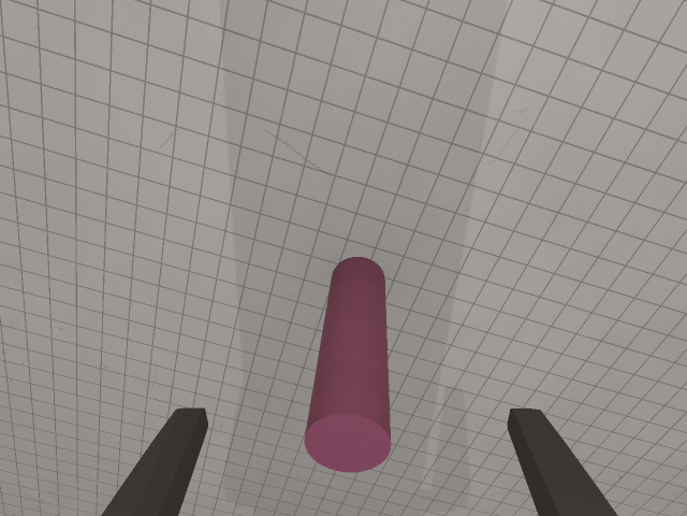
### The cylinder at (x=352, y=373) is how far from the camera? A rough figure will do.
0.11 metres.

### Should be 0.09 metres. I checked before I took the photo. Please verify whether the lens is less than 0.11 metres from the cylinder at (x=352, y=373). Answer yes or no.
Yes.

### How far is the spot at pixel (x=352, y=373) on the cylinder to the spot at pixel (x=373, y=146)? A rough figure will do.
0.06 metres.

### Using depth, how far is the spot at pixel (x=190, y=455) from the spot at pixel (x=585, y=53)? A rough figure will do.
0.12 metres.

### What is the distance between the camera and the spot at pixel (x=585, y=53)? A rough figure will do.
0.1 metres.

